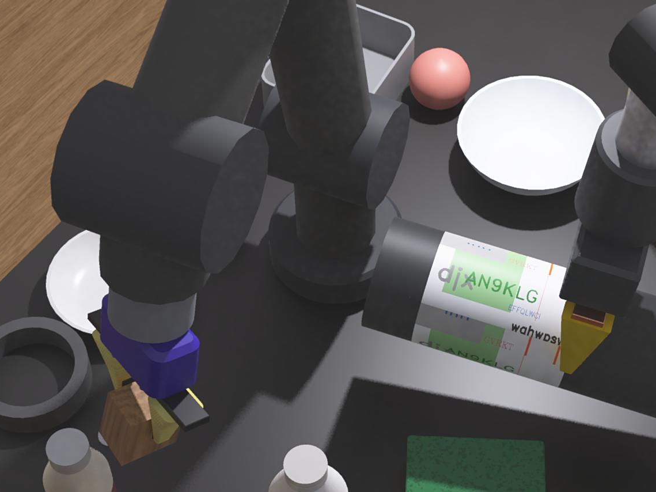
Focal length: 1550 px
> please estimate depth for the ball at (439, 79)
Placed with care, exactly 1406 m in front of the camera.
About 1406 mm, going by the photo. Is 1406 m a typo?
